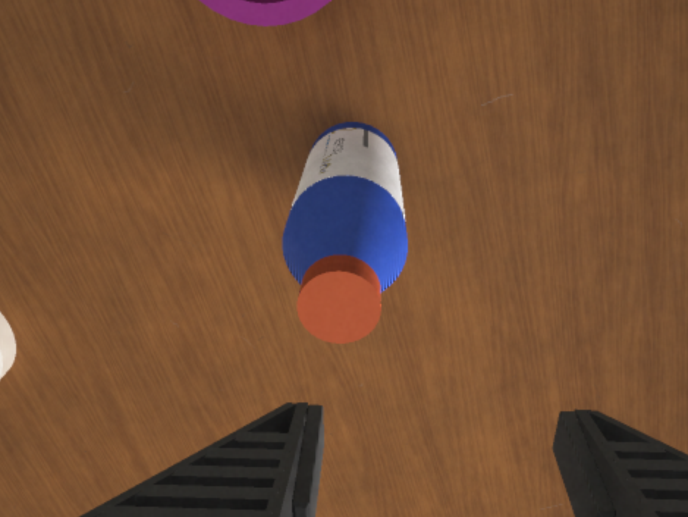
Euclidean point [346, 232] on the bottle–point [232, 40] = 6 inches
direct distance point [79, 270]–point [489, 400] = 12 inches
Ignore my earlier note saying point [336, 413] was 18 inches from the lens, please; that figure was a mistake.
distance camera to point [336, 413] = 17 inches
